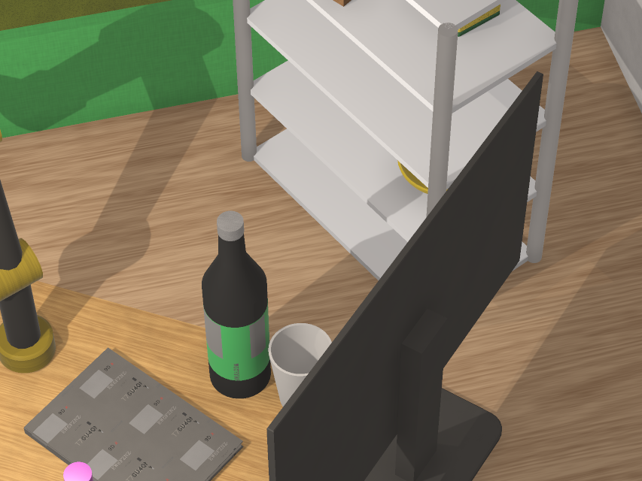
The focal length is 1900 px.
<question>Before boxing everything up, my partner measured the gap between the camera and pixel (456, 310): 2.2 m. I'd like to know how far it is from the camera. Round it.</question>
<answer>The z-distance from the camera to pixel (456, 310) is 2.2 m.</answer>
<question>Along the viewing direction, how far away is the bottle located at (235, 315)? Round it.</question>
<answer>The camera is separated from the bottle located at (235, 315) by 2.2 m.</answer>
